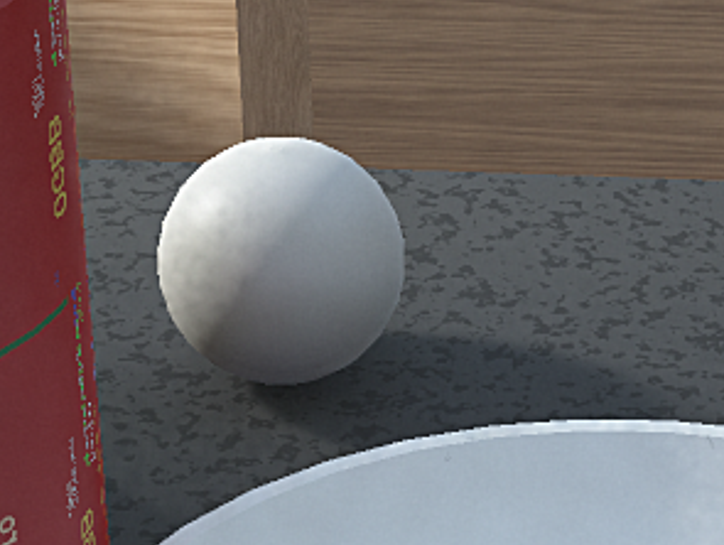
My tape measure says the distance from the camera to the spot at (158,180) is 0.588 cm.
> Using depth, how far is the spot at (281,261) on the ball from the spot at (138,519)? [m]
about 0.044m
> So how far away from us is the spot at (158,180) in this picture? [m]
It looks closer to 0.588m, so I'd double-check that 0.588 cm.
